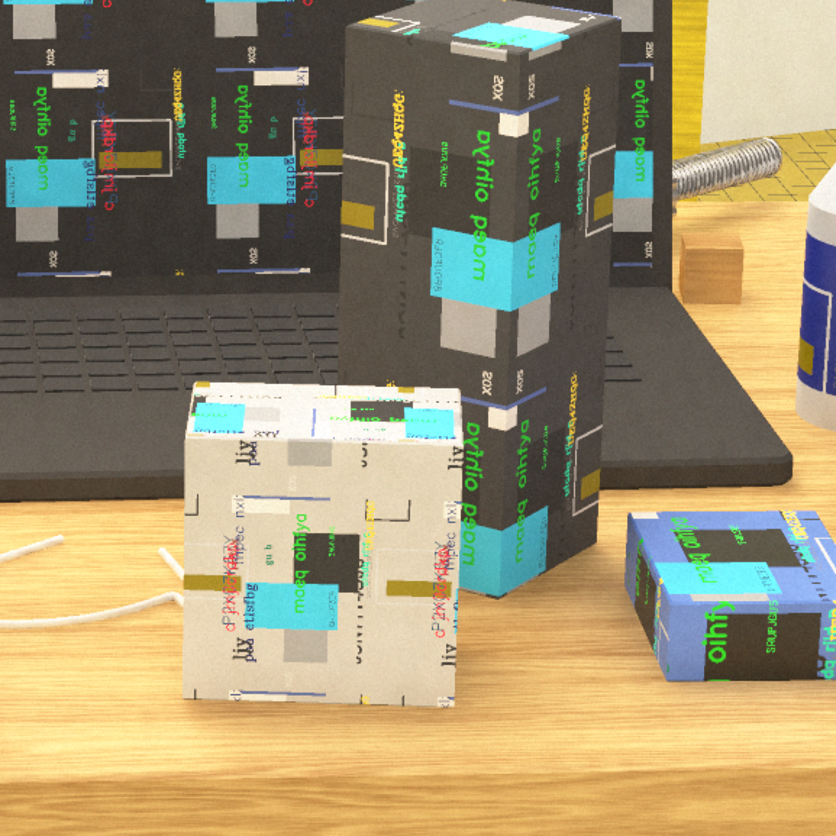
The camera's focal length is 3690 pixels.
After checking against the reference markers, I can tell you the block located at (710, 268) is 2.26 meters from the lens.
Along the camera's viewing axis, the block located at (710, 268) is 2.26 meters out.
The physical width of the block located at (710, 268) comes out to 0.04 meters.
